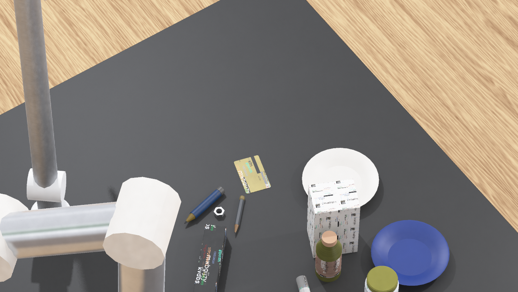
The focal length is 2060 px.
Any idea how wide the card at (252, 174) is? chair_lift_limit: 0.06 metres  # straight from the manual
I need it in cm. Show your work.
Depth ≈ 426.5 cm
Edge pixels: (240, 179), (263, 169)
Apparent span = √((263 − 240)² + (179 − 169)²) = 25 px
Real span = depth × apparent span / focal length = 426.5 × 25 / 2060 = 5.2 cm
